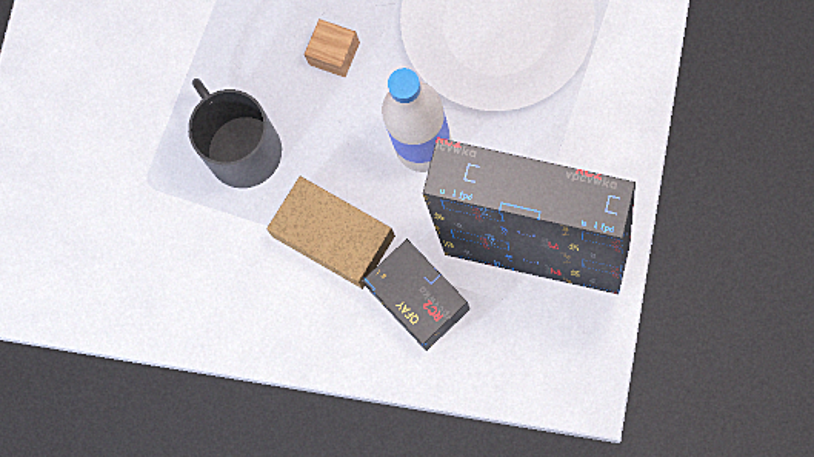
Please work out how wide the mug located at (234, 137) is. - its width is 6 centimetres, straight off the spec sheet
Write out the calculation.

True span: about 6.0 cm (your figure)
There's nothing to calculate: the width is 6.0 cm.
